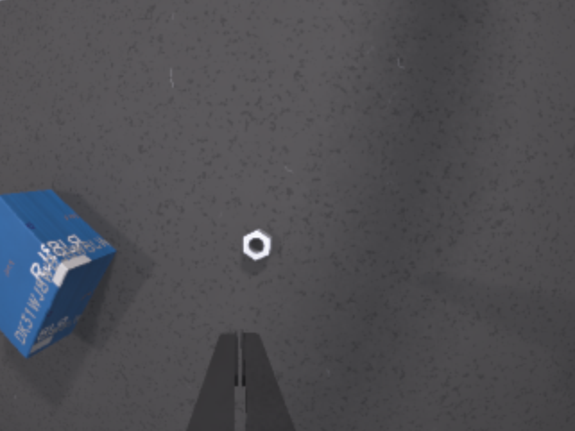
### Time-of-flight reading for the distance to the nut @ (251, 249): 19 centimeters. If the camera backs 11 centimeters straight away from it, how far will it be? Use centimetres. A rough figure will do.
30 centimeters

